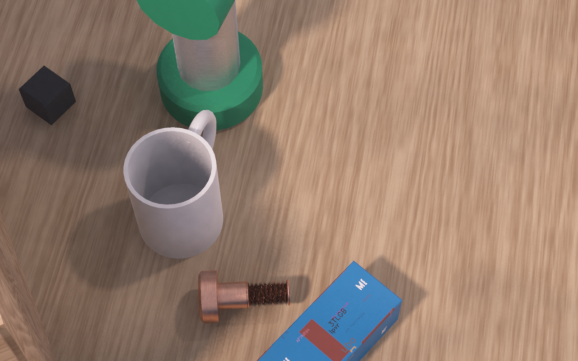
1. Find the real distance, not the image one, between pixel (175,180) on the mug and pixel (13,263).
15 centimeters
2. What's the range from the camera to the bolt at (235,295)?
77.7 centimeters
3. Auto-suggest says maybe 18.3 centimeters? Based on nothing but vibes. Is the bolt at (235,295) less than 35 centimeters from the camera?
no
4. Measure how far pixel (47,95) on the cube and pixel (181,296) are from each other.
19.6 centimeters
